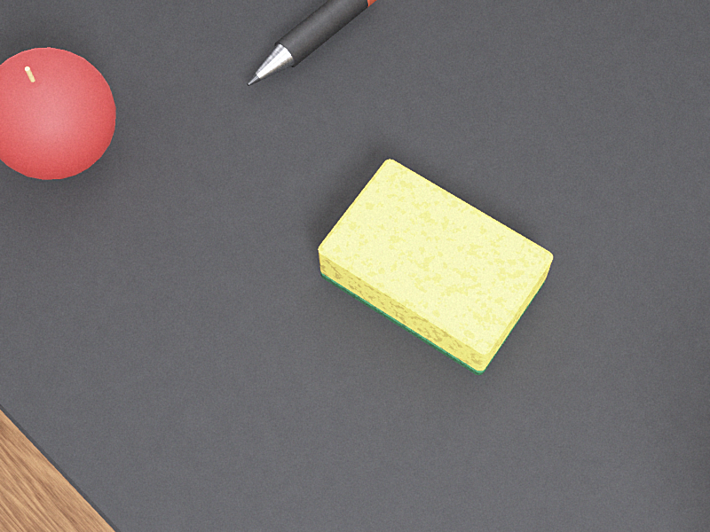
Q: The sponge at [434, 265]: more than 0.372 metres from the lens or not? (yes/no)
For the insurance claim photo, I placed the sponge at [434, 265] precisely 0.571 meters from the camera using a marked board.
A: Yes
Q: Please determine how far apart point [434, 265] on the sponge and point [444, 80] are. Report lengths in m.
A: About 0.138 metres
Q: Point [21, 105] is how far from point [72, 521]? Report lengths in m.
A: About 0.995 metres
